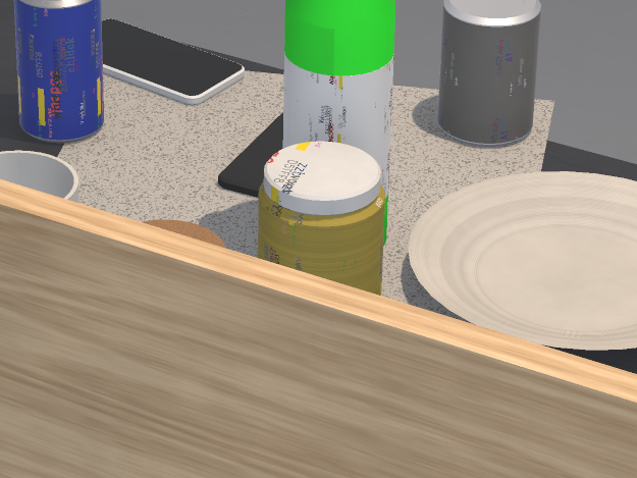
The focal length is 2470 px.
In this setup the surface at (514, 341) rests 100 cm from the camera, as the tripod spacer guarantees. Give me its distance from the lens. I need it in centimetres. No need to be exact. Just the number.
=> 100
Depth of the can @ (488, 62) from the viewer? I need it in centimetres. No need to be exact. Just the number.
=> 169
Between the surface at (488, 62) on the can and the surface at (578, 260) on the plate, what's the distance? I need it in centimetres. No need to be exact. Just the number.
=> 17
